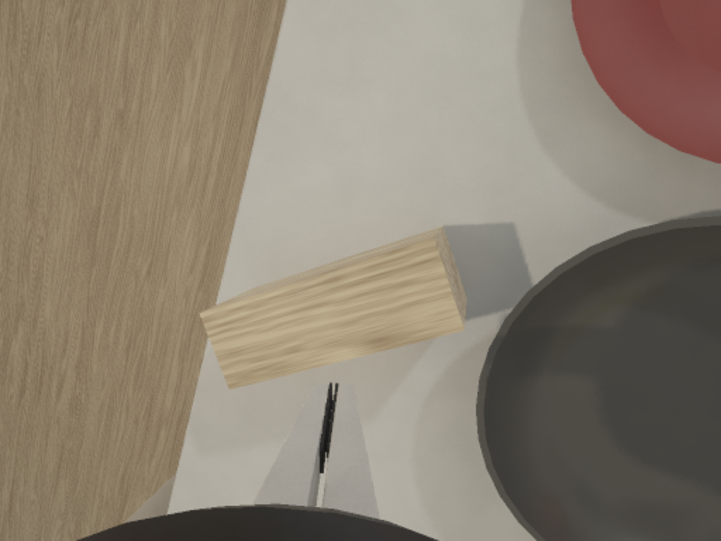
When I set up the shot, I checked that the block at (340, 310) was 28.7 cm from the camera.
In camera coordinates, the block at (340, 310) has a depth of 28.7 cm.
